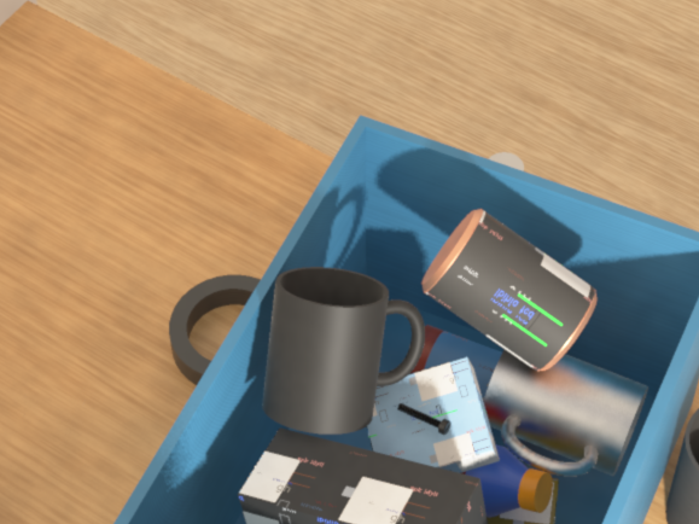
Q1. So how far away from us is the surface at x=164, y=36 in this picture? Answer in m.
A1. 3 metres

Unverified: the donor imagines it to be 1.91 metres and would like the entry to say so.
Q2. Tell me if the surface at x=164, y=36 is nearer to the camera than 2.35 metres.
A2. no

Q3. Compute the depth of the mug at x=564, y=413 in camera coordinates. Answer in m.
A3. 1.36 metres

